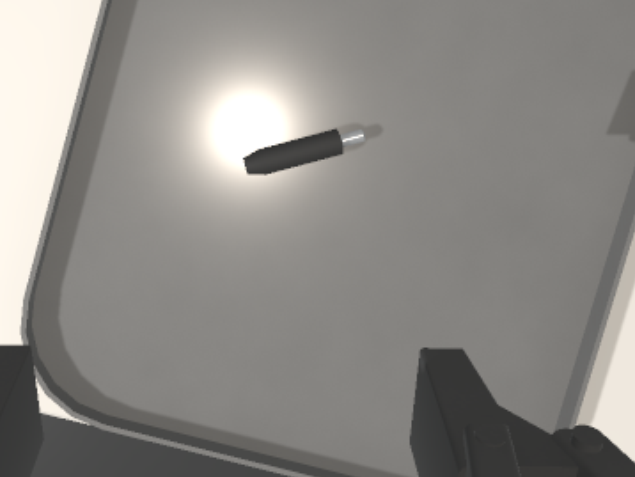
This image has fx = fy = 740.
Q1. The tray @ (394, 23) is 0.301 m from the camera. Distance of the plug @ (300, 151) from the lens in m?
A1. 0.292

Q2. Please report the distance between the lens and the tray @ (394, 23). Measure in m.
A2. 0.301

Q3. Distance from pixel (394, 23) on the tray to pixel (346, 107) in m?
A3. 0.039

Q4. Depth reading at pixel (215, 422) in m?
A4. 0.315

